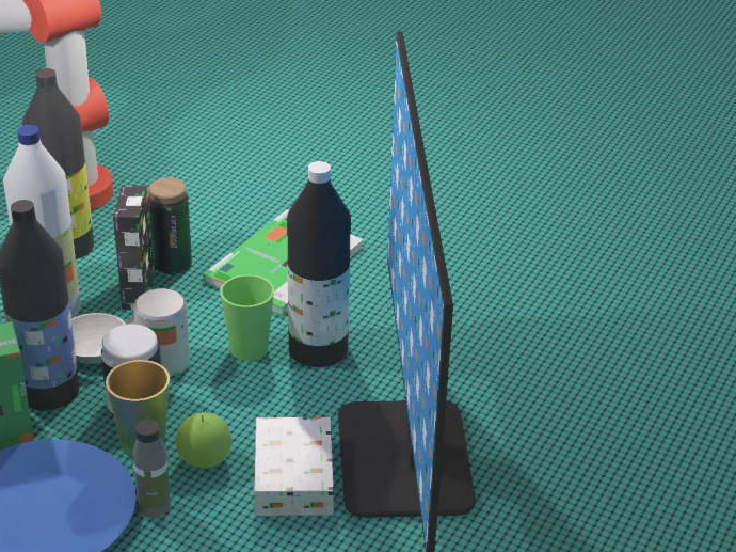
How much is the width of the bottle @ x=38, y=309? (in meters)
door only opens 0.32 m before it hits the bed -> about 0.09 m
